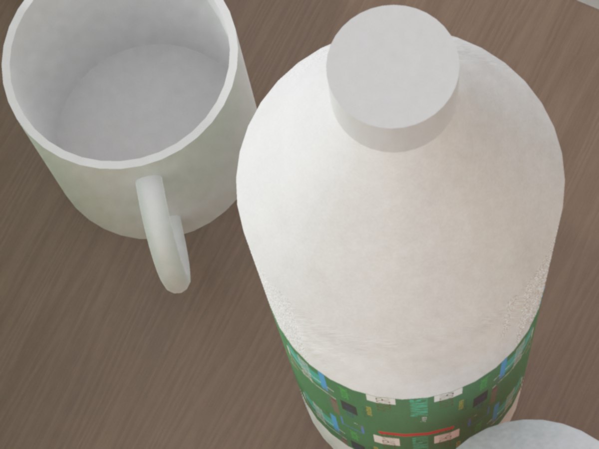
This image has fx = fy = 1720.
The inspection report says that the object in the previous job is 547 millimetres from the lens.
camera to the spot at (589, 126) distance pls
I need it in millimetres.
708 millimetres.
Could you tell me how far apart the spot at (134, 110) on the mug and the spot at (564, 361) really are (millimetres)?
205 millimetres.
